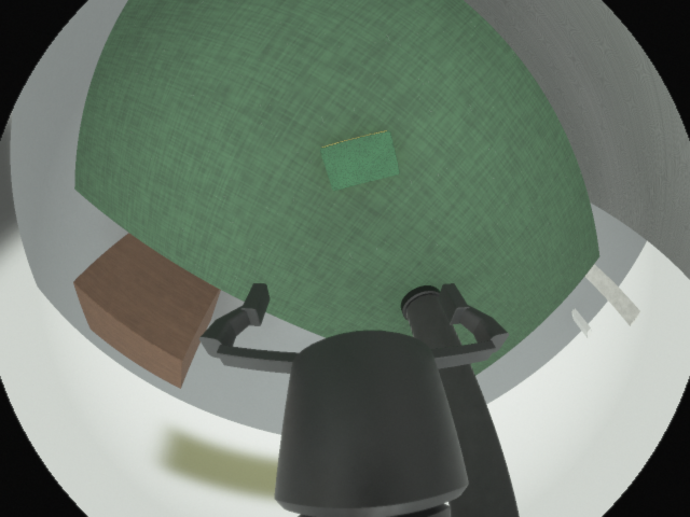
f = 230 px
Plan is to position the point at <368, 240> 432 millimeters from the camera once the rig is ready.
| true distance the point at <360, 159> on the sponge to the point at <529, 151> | 314 millimeters |
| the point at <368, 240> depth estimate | 365 millimeters |
